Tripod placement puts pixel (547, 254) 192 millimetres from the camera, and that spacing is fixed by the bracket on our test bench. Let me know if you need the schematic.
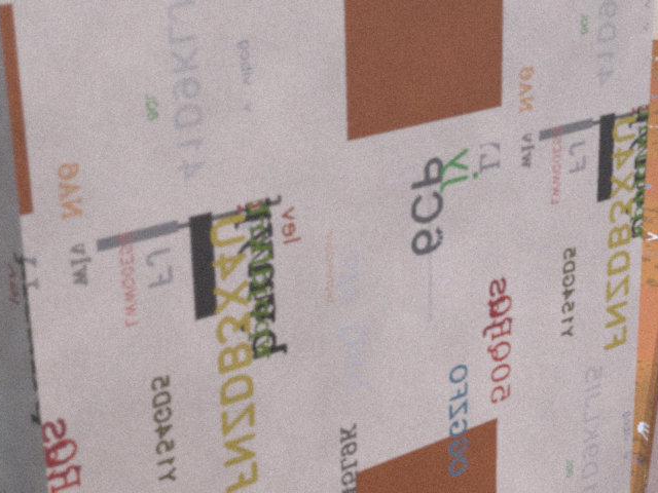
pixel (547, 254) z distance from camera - 192 millimetres.
